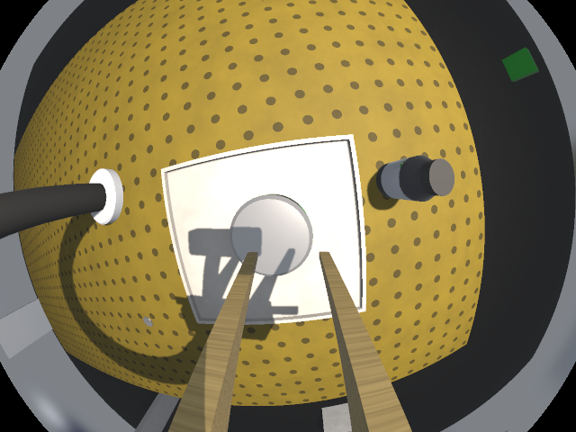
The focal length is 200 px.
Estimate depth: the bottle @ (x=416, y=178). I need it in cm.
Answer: 14.2 centimetres.
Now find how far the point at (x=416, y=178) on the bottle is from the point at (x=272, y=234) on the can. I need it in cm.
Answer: 14.2 centimetres.
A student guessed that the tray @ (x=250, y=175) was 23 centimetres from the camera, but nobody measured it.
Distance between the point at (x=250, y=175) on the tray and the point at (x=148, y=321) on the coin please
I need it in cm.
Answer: 31.5 centimetres.
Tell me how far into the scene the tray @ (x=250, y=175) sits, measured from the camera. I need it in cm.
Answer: 22.2 centimetres.
